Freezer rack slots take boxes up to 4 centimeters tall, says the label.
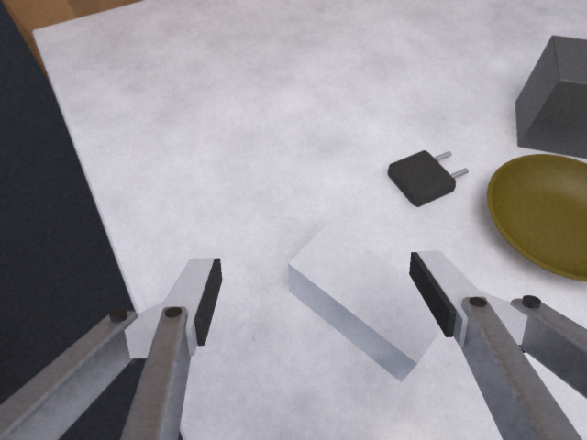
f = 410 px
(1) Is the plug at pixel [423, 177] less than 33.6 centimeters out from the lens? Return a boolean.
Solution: true
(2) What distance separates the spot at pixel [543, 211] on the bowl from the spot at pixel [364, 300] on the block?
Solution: 16 centimeters
